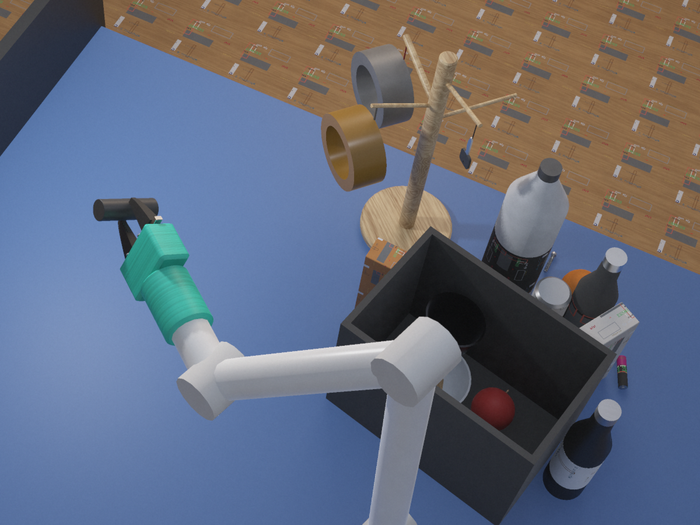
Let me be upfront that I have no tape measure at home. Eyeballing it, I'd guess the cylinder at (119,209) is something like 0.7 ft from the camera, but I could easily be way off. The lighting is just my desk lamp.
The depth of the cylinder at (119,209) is 4.8 ft.
